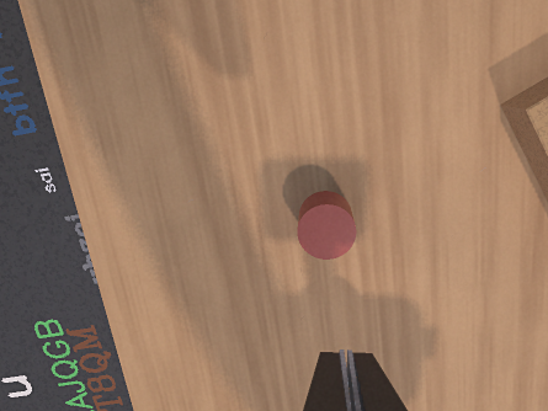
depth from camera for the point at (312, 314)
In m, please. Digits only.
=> 0.25
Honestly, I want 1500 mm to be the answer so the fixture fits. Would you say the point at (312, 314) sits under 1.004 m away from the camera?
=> yes
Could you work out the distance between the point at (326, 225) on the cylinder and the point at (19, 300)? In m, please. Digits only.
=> 0.191
